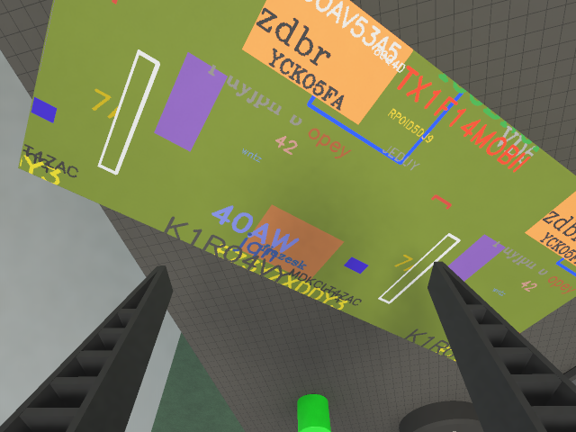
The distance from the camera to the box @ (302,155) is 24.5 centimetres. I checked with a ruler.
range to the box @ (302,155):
24.5 centimetres.
